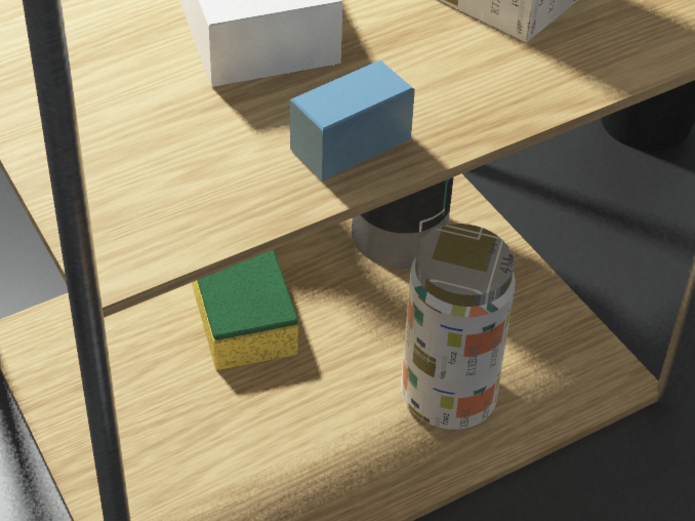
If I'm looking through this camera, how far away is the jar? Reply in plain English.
It's about 87.5 centimeters away.

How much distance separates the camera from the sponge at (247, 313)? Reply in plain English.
Somewhere near 98.8 centimeters.

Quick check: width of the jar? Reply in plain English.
6.5 centimeters

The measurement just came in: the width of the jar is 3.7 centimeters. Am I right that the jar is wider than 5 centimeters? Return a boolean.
false

